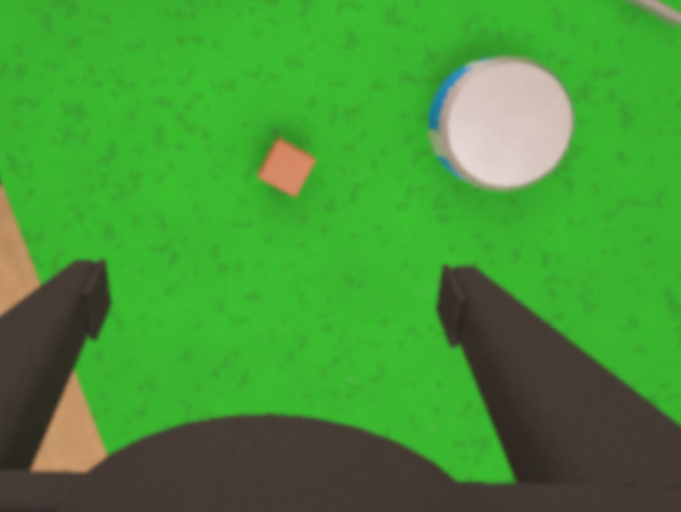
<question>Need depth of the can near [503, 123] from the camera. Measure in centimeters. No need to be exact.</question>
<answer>Around 38 cm.</answer>
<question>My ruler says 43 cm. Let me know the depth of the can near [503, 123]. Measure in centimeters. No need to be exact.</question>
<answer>43 cm.</answer>
